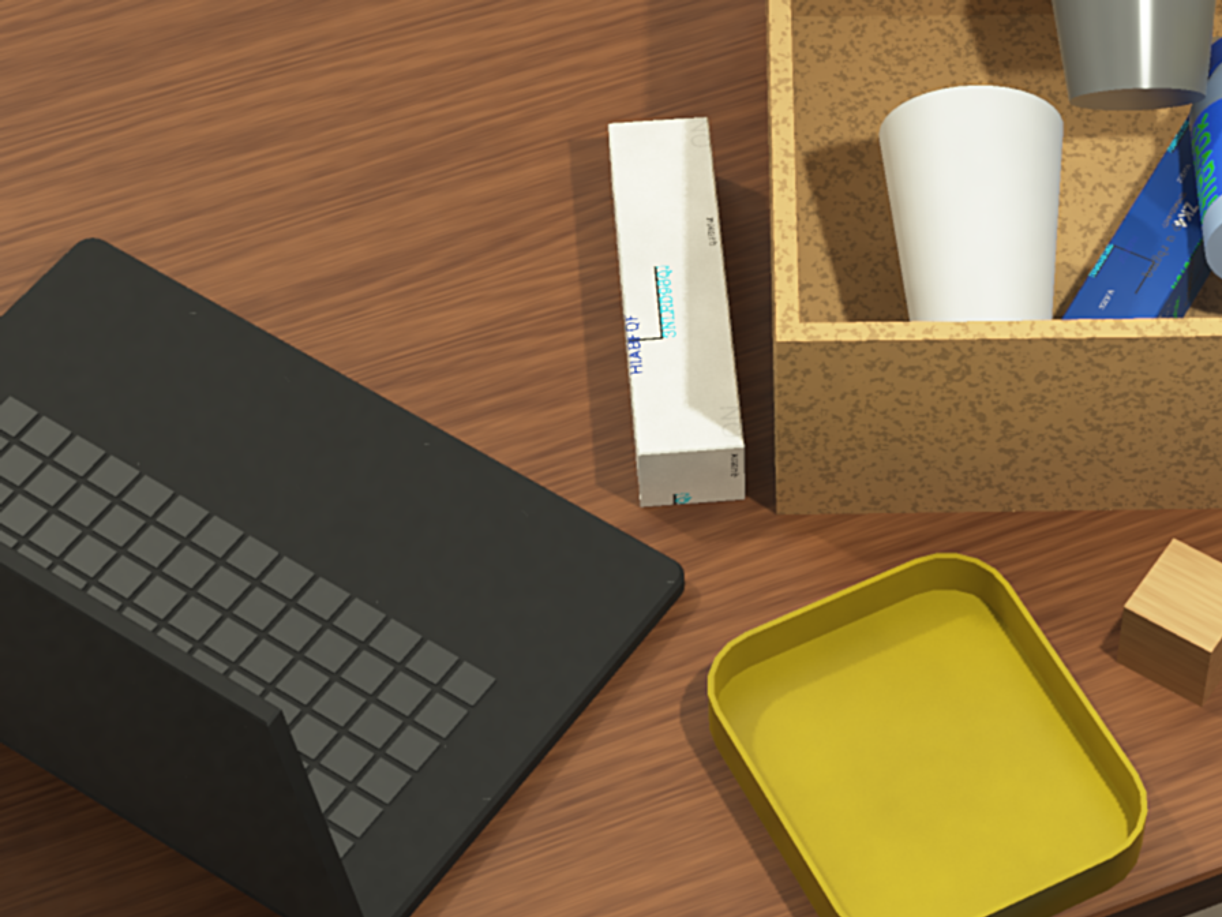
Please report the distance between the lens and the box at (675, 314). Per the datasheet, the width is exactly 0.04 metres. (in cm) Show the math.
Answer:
True span = 4.0 cm, as given
Endpoints: (623, 316), (727, 307)
Apparent span = sqrt((727 - 623)^2 + (316 - 307)^2) = 104 px
Focal length ≈ 3730 px
Depth = focal length * true span / apparent span = 3730 * 4.0 / 104 = 143.5 cm
